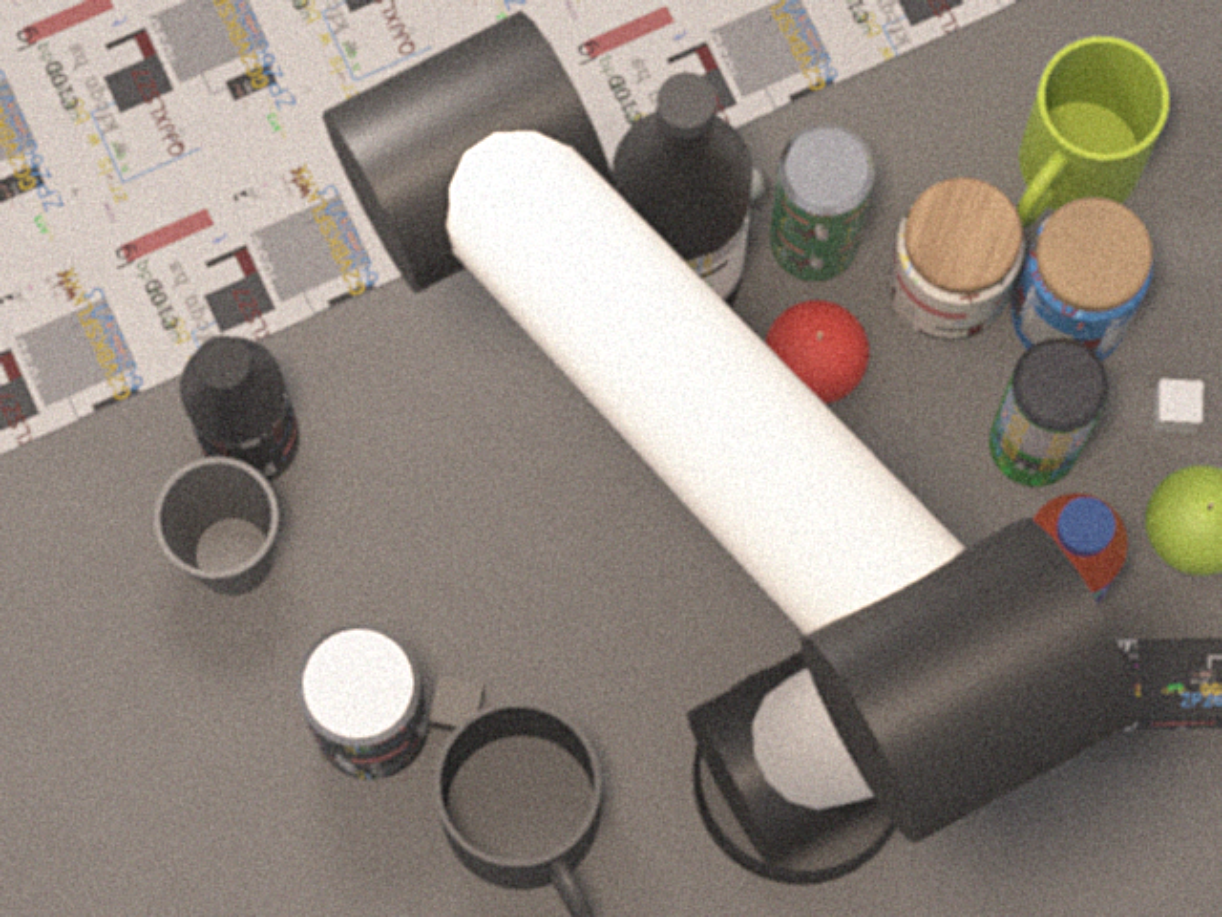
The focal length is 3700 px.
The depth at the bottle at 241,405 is 2 metres.
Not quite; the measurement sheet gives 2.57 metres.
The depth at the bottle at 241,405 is 2.57 metres.
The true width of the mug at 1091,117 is 0.09 metres.
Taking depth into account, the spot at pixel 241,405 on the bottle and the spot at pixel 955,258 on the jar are 0.52 metres apart.
